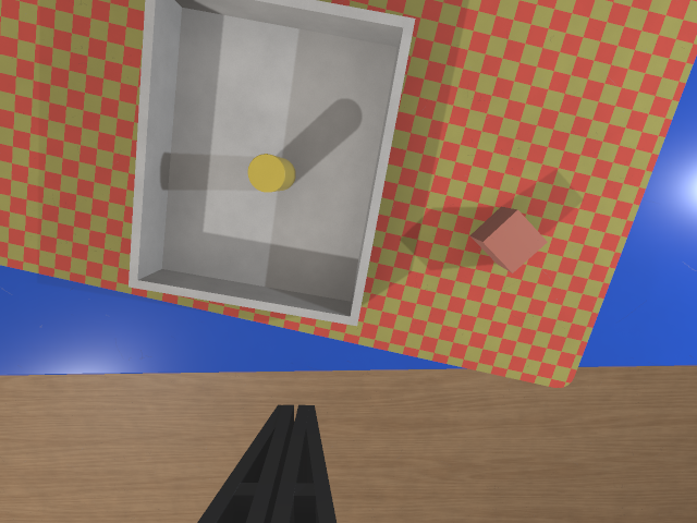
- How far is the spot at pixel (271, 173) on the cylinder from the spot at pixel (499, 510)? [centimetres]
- Estimated: 137.8 cm.
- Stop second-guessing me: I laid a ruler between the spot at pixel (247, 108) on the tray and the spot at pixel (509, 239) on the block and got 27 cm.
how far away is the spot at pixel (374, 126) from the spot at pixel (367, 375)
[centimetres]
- 101.4 cm
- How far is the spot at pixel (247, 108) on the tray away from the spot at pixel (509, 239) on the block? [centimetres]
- That's given as 27 cm.
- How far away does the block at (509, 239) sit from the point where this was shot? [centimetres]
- 35.1 cm.
